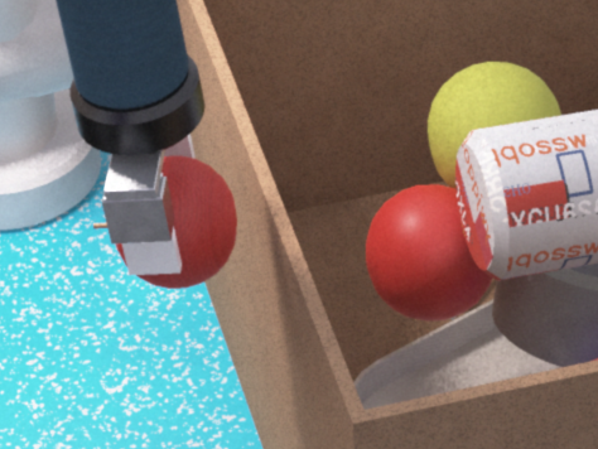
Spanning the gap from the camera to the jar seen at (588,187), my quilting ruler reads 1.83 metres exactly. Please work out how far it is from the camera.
1.83 metres
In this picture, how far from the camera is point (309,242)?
2.19 metres
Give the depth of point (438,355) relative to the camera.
2.08 metres
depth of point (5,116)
2.18 metres
